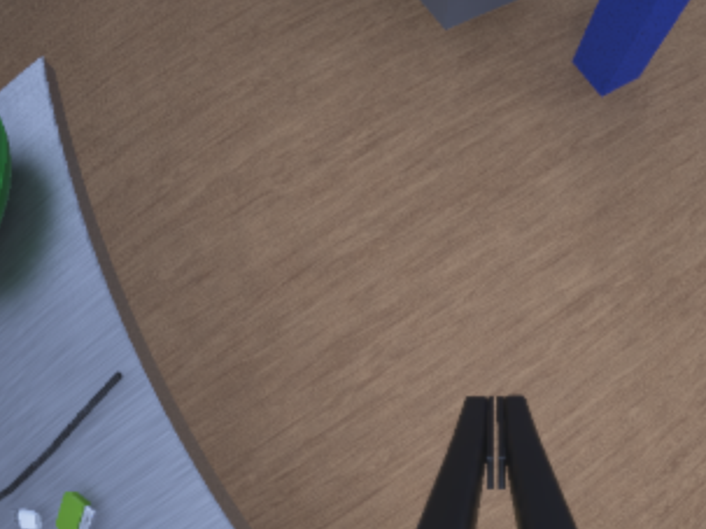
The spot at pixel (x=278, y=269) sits 1353 millimeters from the camera.
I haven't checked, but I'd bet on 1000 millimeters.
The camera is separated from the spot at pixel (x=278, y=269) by 1353 millimeters.
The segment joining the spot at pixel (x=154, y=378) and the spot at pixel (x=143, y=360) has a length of 16 millimeters.
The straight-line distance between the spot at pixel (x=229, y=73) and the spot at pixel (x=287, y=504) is 1214 millimeters.
